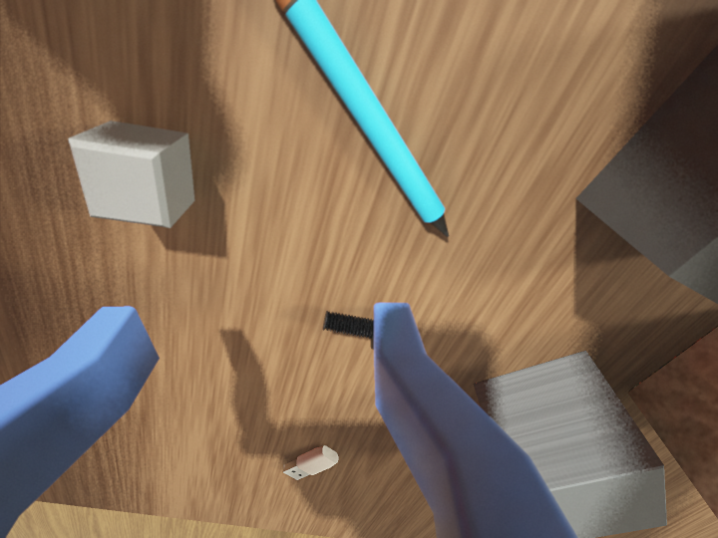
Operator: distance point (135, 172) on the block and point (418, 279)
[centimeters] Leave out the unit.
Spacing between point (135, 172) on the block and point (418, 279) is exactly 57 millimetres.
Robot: 5.7
